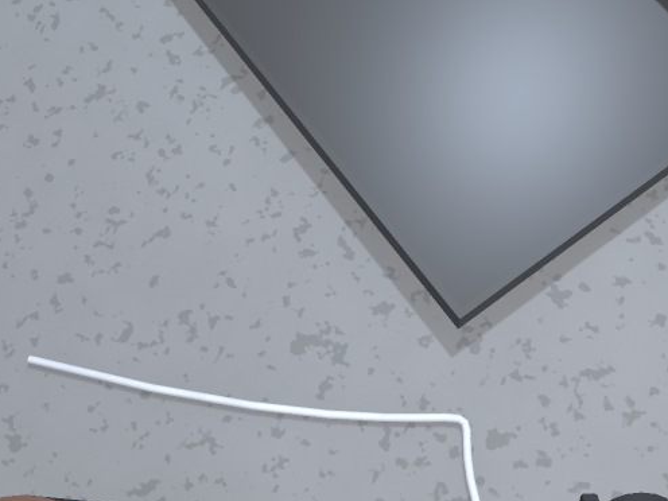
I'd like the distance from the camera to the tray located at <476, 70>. 15.5 in.
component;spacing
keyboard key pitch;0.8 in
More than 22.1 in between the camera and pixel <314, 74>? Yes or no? No.
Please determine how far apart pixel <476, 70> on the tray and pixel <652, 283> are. 4.9 in.
